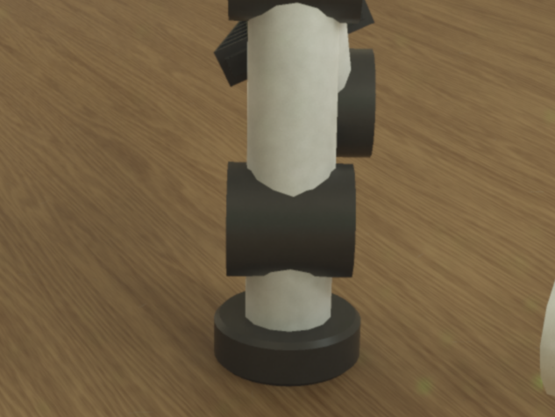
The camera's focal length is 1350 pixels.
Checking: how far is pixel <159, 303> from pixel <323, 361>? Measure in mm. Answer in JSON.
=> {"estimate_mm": 191}
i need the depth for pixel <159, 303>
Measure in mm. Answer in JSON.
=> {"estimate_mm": 1109}
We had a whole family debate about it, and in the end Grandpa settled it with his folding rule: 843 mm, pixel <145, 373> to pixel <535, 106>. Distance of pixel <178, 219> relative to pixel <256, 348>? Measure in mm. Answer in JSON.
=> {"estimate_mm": 345}
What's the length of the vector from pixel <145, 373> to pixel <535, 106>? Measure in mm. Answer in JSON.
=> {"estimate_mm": 843}
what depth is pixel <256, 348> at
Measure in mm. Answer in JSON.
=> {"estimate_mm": 966}
